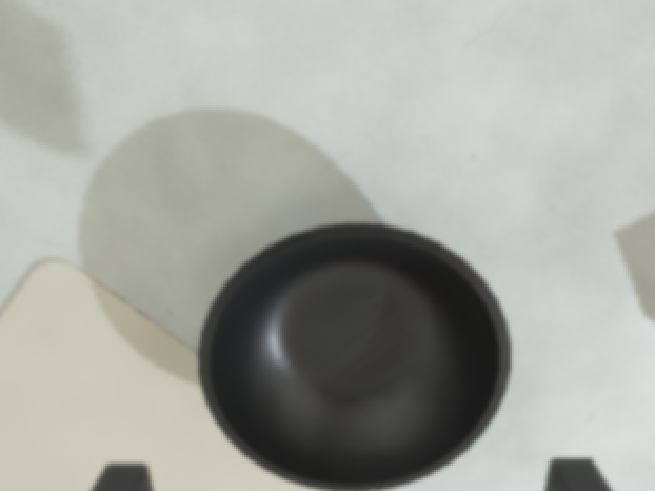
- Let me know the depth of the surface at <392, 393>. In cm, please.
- About 15.9cm from the camera.
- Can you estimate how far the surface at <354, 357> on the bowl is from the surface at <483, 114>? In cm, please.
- Roughly 7.7cm.
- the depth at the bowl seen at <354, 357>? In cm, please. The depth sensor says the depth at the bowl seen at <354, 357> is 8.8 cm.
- Depth: 8.8cm.
